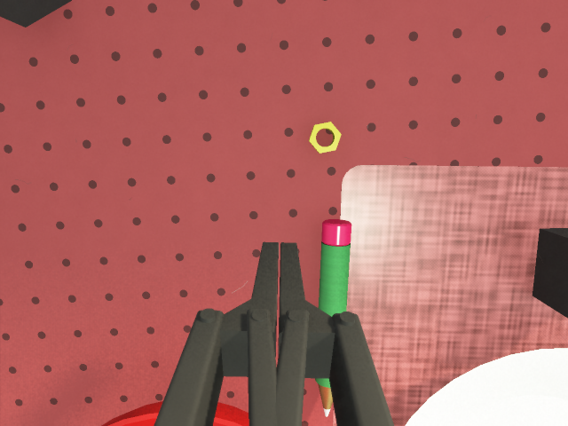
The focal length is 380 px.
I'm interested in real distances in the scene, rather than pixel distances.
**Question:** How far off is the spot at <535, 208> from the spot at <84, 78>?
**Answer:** ~276 millimeters

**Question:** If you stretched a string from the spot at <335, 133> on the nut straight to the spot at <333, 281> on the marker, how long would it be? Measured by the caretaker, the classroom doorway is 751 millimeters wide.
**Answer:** They're about 85 millimeters apart.

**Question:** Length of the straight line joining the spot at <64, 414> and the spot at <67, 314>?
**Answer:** Around 73 millimeters.

